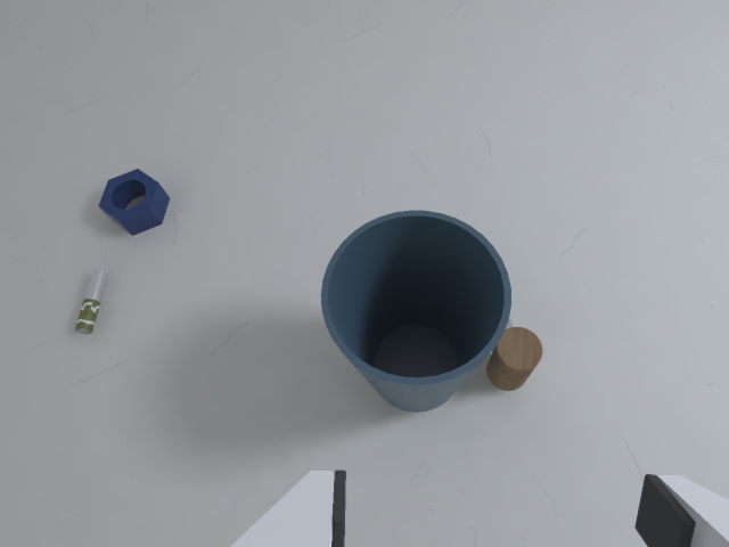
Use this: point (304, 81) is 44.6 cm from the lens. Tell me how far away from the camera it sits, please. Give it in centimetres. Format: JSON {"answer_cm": 44.6}
